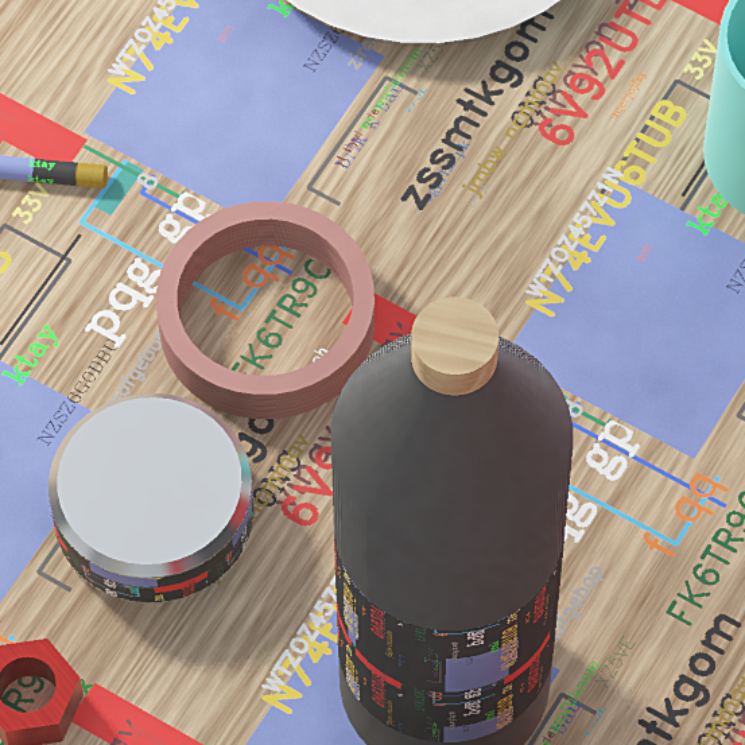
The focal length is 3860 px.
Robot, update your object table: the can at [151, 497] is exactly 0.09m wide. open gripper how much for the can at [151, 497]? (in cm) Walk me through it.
Actual span = 9.0 cm, as given
So the width is 9.0 cm.
